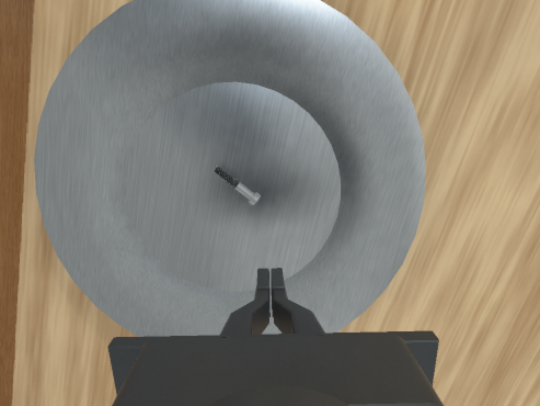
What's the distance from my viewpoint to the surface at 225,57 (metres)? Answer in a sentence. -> The range from the camera to the surface at 225,57 is 0.208 m.
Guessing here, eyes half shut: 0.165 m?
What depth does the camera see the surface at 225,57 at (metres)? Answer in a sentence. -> The distance from the camera to the surface at 225,57 is 0.208 m.
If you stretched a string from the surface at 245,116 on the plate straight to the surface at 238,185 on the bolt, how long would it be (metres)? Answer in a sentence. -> Between the surface at 245,116 on the plate and the surface at 238,185 on the bolt, the distance is 0.047 m.
